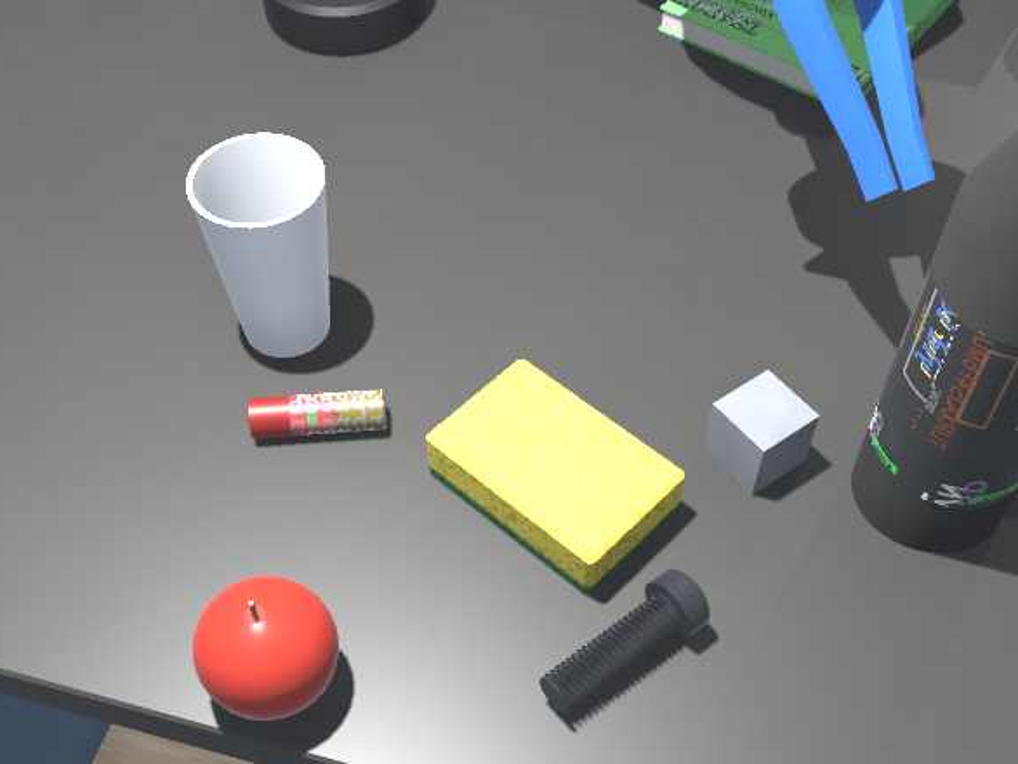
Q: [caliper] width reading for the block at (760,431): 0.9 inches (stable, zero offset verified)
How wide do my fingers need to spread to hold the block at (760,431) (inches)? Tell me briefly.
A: 0.9 inches, as you mentioned.
